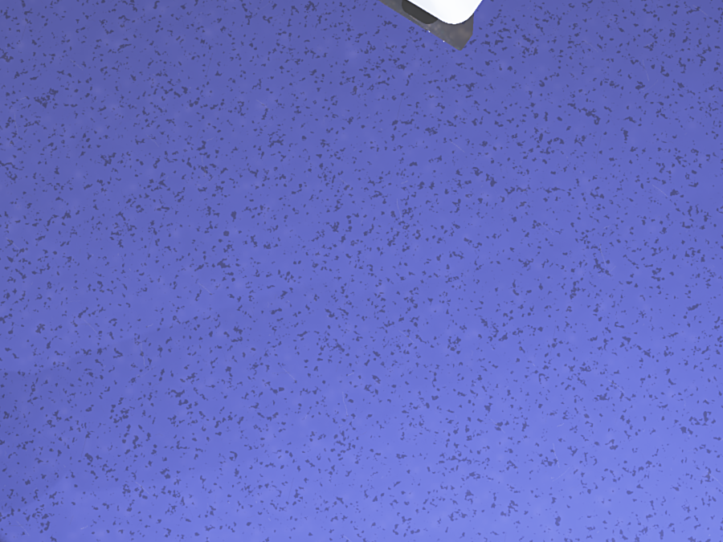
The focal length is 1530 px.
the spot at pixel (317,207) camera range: 1.299 m.
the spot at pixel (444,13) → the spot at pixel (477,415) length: 0.476 m.
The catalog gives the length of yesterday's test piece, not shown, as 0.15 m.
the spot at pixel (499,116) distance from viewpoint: 1.315 m.
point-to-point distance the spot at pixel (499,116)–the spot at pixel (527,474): 0.313 m.
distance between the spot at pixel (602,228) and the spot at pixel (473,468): 0.23 m.
